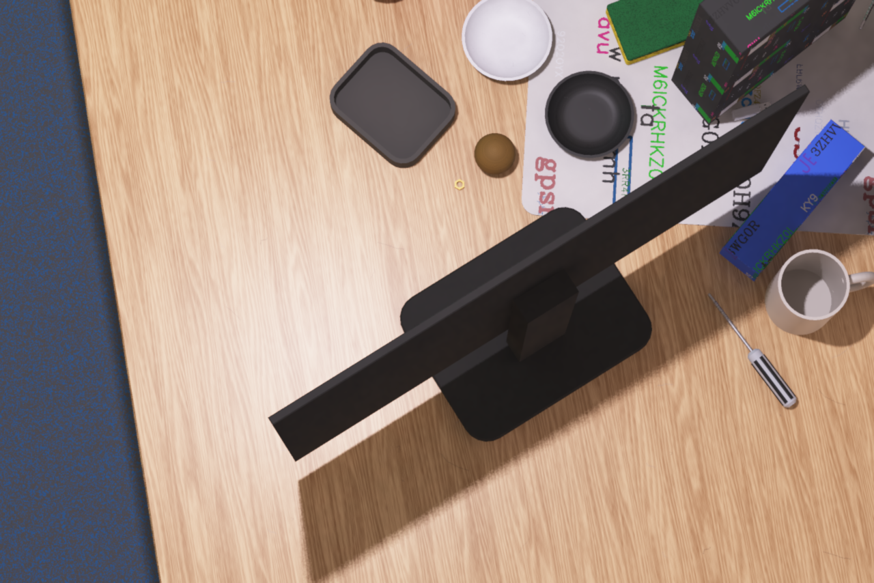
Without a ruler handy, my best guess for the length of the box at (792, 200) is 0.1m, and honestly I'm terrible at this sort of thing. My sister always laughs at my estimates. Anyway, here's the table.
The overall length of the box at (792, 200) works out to 0.2m.
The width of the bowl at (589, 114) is 0.1m.
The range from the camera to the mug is 2.6m.
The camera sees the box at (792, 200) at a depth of 2.6m.
